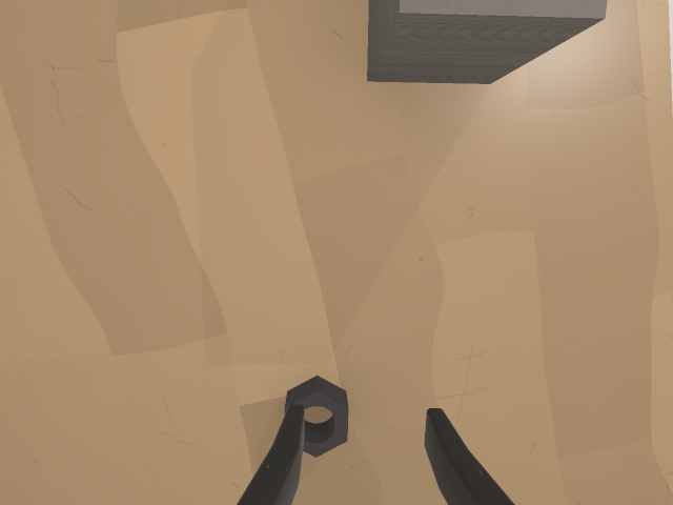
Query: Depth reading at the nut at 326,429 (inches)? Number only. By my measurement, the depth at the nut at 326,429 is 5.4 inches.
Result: 5.4
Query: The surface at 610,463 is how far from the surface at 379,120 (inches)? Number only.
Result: 6
